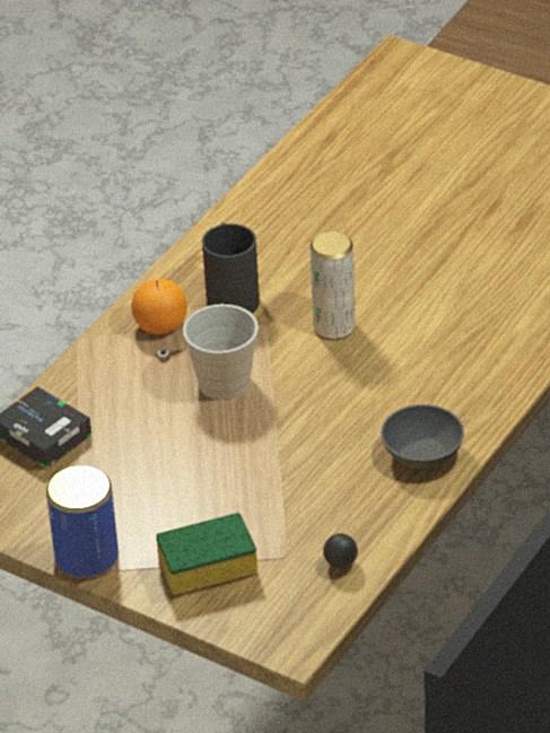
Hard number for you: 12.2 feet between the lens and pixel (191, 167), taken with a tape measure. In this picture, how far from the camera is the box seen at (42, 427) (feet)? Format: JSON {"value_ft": 8.4}
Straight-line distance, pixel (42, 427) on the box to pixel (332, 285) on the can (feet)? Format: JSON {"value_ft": 1}
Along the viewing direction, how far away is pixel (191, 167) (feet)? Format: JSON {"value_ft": 12.2}
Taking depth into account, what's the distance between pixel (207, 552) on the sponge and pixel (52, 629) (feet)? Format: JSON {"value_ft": 2.3}
